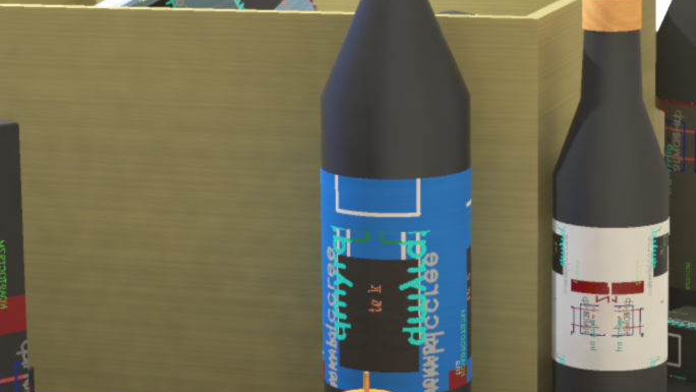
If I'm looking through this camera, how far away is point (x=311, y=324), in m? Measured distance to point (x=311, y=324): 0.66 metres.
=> 0.66 metres
